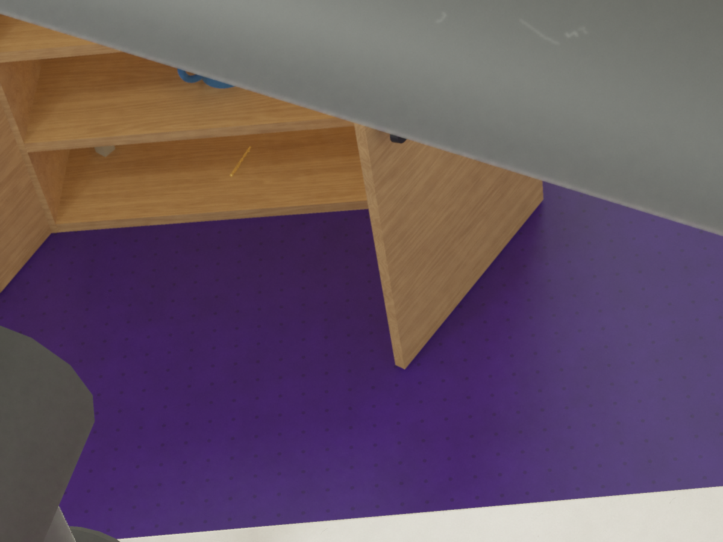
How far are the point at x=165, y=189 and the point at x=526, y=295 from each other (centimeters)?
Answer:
53 centimetres.
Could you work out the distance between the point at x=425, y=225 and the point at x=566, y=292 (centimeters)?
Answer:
26 centimetres.
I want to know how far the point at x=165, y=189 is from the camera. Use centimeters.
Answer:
221 centimetres.
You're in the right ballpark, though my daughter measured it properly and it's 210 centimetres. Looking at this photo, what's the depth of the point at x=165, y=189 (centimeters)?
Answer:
210 centimetres.
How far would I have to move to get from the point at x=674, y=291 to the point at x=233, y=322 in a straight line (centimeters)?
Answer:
54 centimetres.
